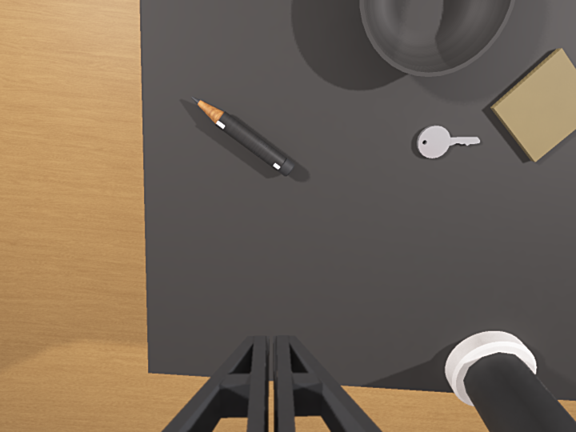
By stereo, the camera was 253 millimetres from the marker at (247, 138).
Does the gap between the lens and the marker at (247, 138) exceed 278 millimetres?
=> no
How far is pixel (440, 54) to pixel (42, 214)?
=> 1047 millimetres
